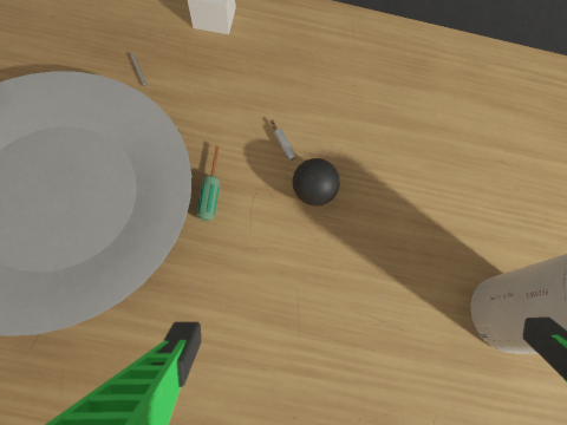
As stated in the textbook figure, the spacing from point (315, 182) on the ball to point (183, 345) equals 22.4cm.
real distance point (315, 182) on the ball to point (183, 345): 22.4cm
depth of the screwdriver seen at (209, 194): 33.9cm
